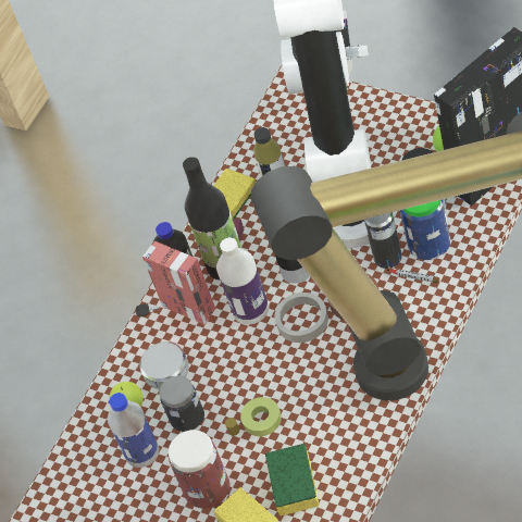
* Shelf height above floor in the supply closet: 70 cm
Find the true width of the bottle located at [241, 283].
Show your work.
Depth ~ 345.2 cm
Endpoints: (223, 286), (258, 274)
Apparent size = sqrt((258 - 223)**2 + (286 - 274)**2) = 37 px
Focal length ~ 1940 px
Actual size = depth * apparent size / focal length = 345.2 * 37 / 1940 = 6.6 cm
